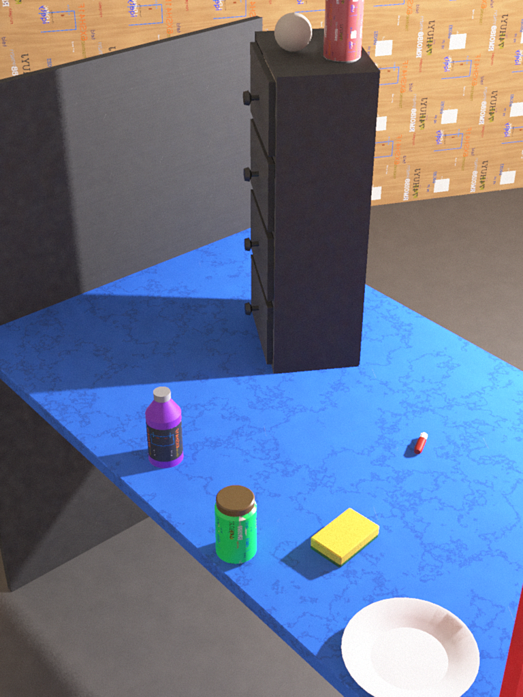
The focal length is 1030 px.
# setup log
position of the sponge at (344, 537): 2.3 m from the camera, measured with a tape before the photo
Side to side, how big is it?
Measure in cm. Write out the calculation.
Depth ≈ 230.0 cm (from the question)
Edges: (331, 521), (357, 552)
Span in the image = √((357 − 331)² + (552 − 521)²) = 40 px
Actual span = depth × span in the image ÷ focal length = 230.0 × 40 ÷ 1030 = 8.9 cm
